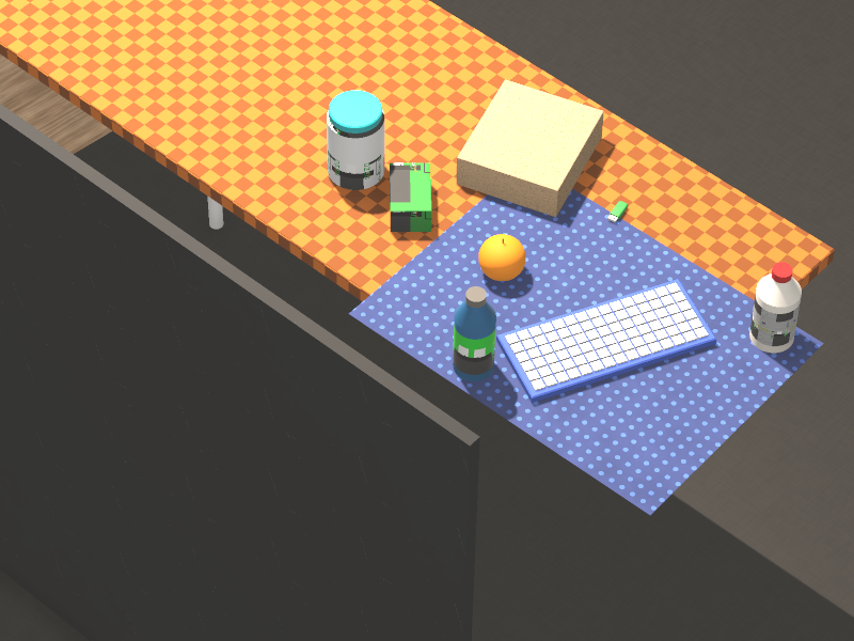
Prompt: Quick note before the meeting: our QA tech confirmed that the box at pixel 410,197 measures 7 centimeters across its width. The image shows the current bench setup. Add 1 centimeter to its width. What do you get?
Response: 8 centimeters

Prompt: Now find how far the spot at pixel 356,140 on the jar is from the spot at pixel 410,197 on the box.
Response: 14 centimeters

